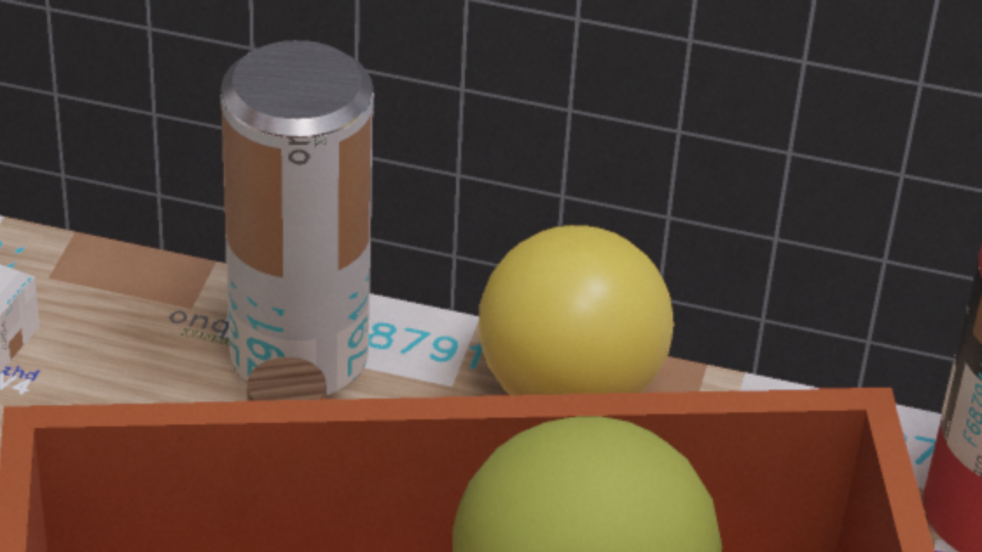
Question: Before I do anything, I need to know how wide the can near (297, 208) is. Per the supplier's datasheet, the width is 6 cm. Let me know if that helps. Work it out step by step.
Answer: Real size = 6.0 cm (given)
There's nothing to calculate: the width is 6.0 cm.
